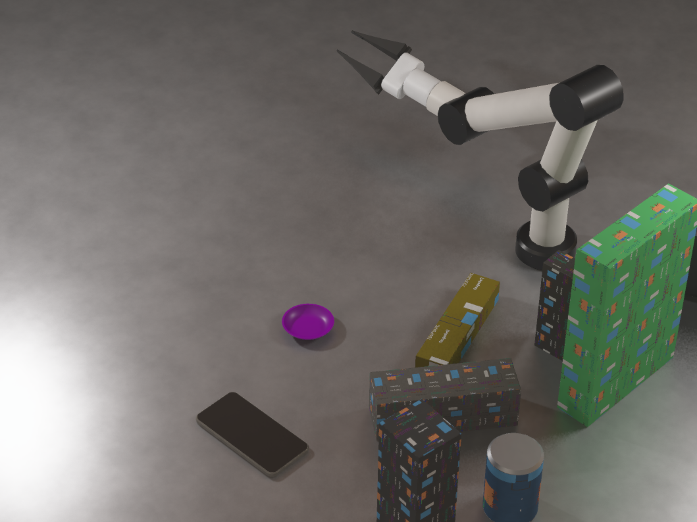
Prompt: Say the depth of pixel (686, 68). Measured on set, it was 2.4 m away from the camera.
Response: 2.4 m from the camera.

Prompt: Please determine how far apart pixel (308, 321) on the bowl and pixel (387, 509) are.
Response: It comes to 0.33 m.

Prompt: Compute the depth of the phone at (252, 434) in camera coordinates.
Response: That's 1.85 m.

